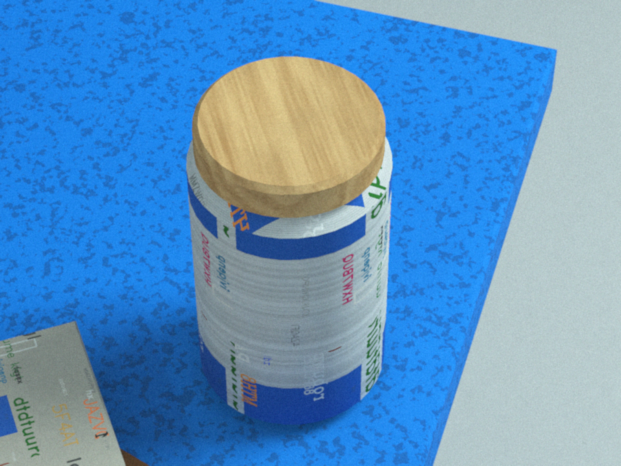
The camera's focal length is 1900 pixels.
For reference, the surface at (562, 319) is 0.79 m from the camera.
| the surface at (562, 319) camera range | 0.79 m |
